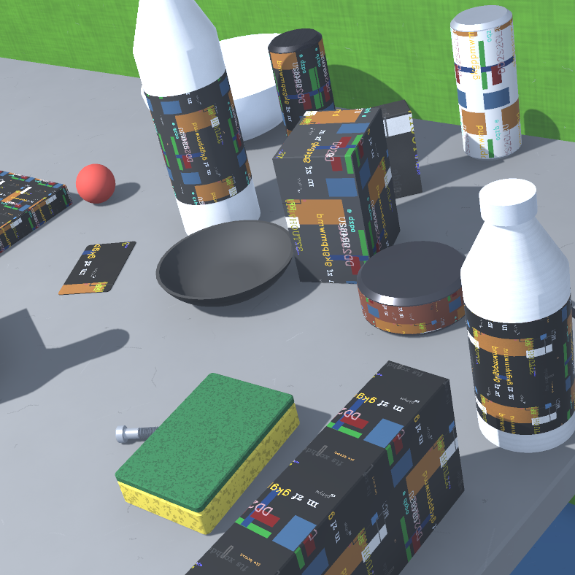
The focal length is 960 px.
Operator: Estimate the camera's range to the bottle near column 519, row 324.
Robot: approximately 541 millimeters
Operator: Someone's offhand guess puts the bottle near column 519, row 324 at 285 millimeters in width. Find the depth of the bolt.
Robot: approximately 692 millimeters
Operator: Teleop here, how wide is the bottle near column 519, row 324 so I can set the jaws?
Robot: approximately 58 millimeters
